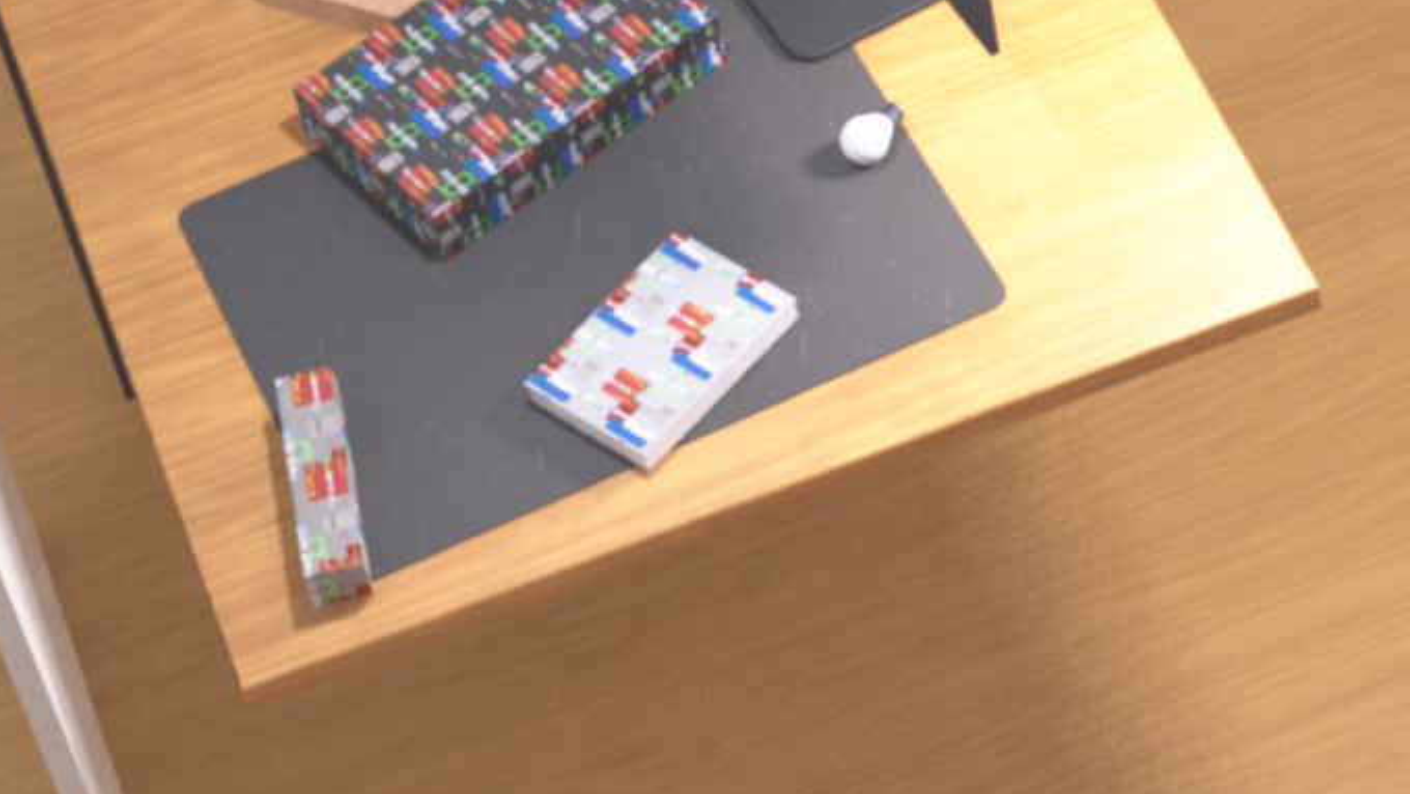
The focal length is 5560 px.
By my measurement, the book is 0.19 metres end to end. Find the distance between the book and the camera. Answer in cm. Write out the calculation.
True size: about 19.0 cm, as given
Opposite edges: (582, 432), (741, 268)
Size in pixels = sqrt((741 - 582)^2 + (432 - 268)^2) = 228 px
Distance from the camera = focal length * true size / size in pixels = 5560 * 19.0 / 228 = 463.3 cm
